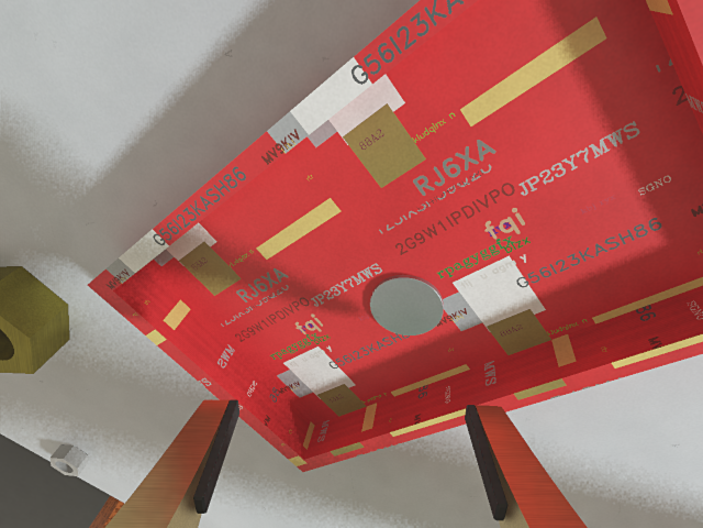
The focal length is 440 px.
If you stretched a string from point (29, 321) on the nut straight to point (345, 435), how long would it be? Approximately 12.7 cm.
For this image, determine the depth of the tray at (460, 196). Approximately 11.8 cm.
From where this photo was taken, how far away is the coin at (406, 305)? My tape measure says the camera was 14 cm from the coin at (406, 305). The stated value is 14 cm.
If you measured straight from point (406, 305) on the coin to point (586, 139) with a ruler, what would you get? Straight line: 6.7 cm.
